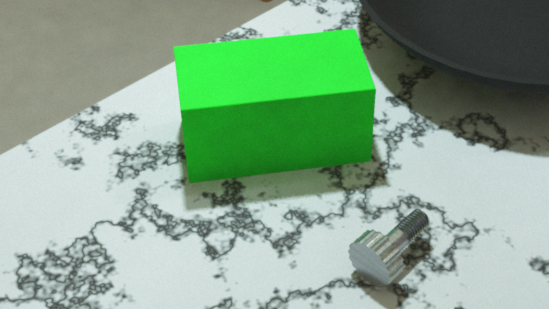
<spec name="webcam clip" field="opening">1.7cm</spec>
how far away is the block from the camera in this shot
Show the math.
Actual size ≈ 7.2 cm
Edge pixels: (181, 115), (375, 93)
Apparent size = sqrt((375 - 181)^2 + (115 - 93)^2) = 195 px
Focal length ≈ 940 px
Distance = focal length * actual size / apparent size = 940 * 7.2 / 195 = 34.7 cm
